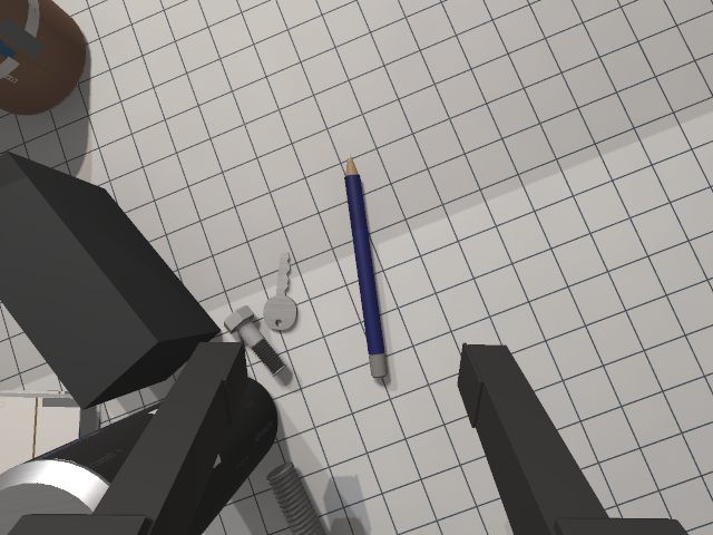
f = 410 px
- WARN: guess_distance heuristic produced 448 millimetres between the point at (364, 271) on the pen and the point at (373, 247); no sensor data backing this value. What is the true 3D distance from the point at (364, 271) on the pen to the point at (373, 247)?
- It comes to 18 millimetres.
